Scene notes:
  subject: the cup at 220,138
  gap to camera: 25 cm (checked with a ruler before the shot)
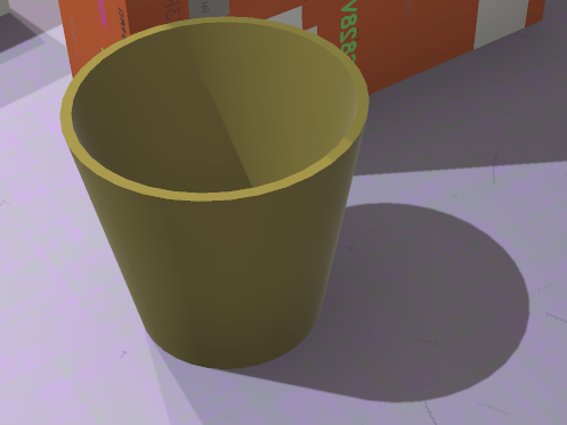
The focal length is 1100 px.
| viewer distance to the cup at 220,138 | 25 cm. |
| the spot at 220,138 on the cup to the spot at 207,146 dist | 0.4 cm. |
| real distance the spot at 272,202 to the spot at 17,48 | 16.4 cm. |
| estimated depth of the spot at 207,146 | 25.1 cm. |
